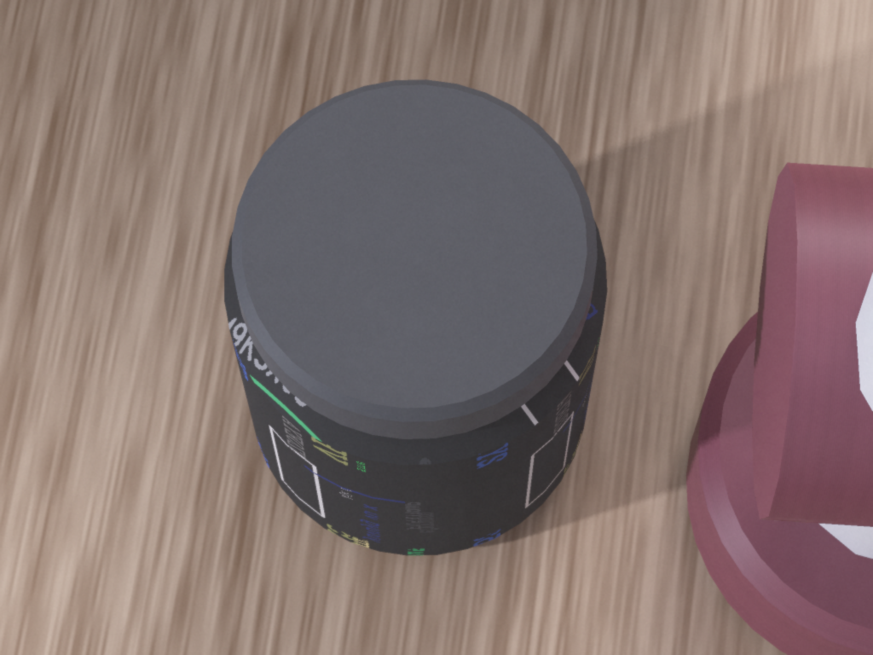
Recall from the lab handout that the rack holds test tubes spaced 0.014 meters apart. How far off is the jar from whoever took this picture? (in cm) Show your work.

Actual span ≈ 7.2 cm
Endpoints: (224, 282), (597, 350)
Span in the image = √((597 − 224)² + (350 − 282)²) = 379 px
Focal length ≈ 2520 px
Depth = focal length × actual span ÷ span in the image = 2520 × 7.2 ÷ 379 = 47.9 cm
